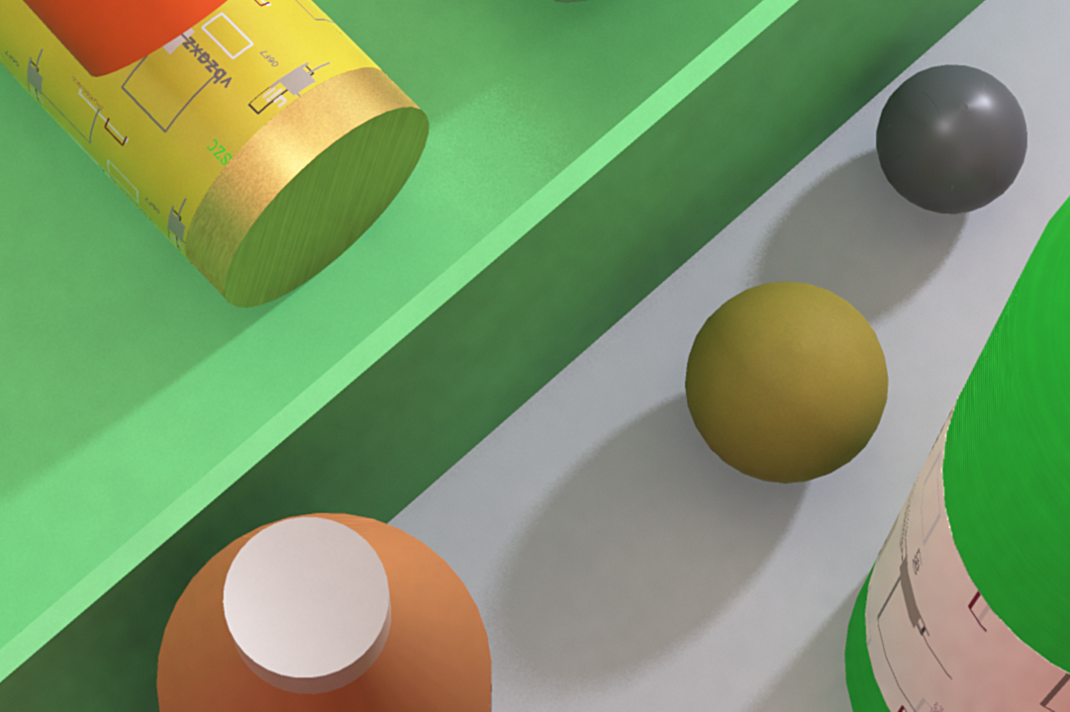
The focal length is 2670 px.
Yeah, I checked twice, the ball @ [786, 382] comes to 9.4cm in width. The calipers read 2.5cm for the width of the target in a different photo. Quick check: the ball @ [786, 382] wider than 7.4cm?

yes

